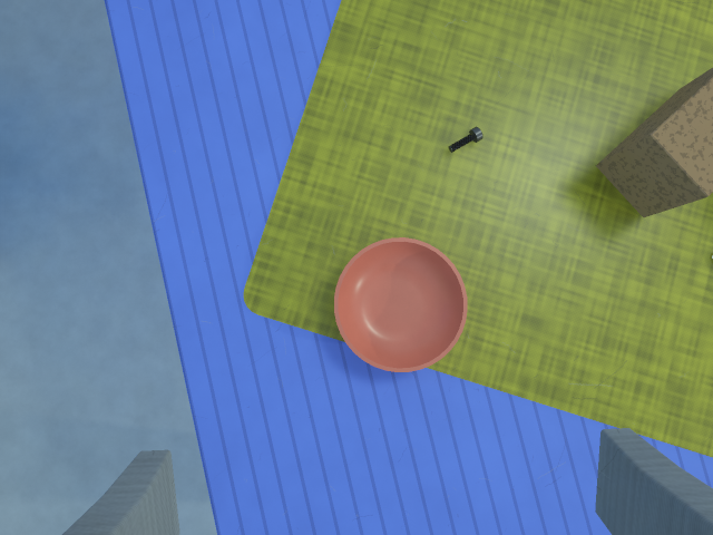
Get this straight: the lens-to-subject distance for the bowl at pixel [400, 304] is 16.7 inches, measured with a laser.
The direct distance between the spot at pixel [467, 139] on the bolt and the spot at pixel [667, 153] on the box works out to 5.5 inches.
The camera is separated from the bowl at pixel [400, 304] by 16.7 inches.
